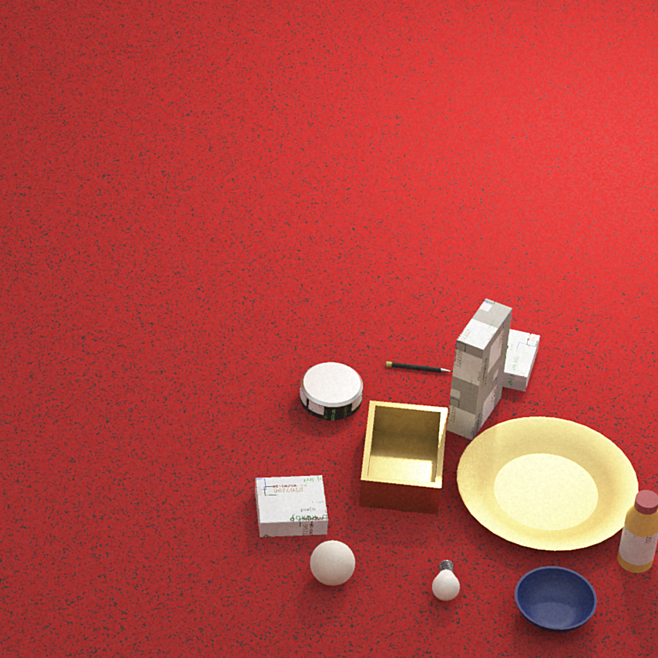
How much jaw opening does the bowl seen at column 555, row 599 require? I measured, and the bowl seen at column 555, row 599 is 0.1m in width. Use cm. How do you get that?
Actual span = 10.0 cm (your figure)
There's nothing to calculate: the width is 10.0 cm.
